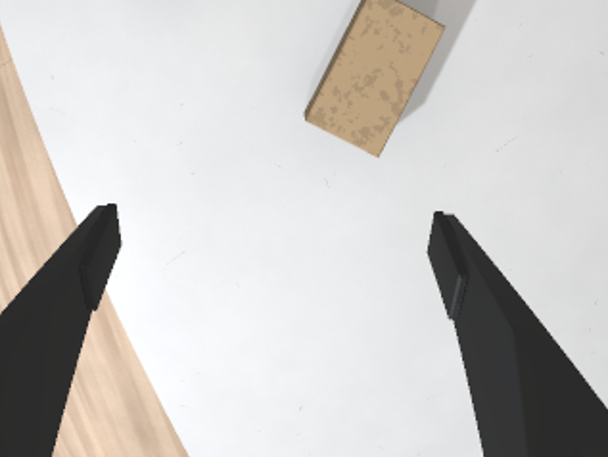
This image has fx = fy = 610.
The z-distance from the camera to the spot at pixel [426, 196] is 282 mm.
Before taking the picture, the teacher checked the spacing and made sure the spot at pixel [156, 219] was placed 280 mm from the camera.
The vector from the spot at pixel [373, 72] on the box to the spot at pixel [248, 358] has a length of 154 mm.
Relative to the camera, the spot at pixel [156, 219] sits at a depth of 280 mm.
